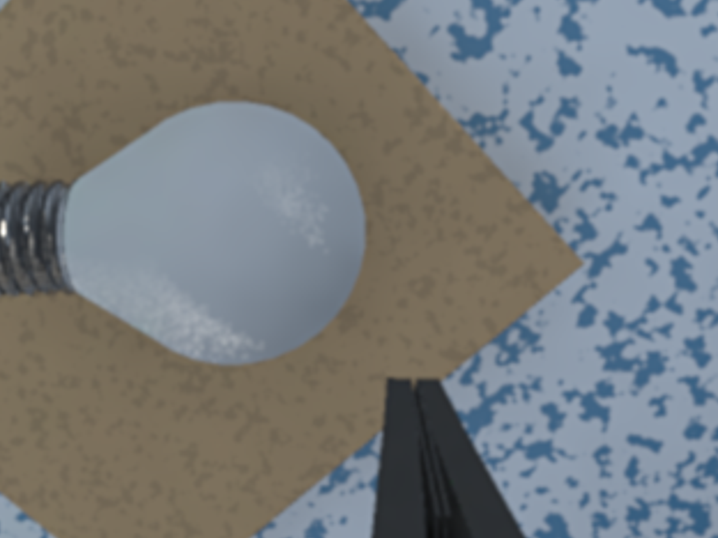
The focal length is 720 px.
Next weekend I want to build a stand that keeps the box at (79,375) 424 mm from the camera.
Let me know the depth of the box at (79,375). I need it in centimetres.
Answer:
20cm
